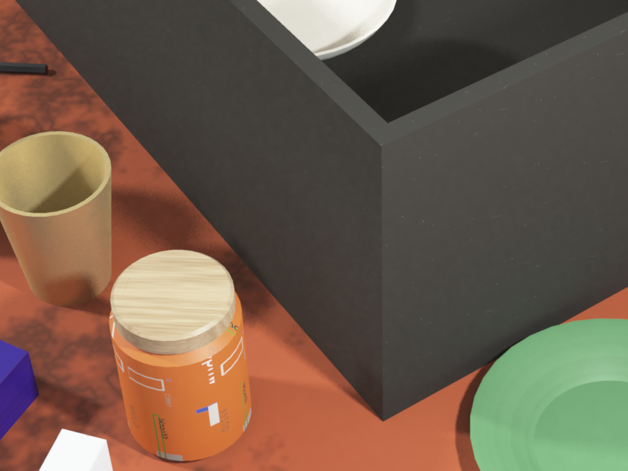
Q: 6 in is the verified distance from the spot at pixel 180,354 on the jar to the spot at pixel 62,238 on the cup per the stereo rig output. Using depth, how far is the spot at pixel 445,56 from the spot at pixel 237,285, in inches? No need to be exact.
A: I get 11 in.
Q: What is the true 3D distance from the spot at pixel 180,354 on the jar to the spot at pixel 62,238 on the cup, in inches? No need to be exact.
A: I get 6 in.
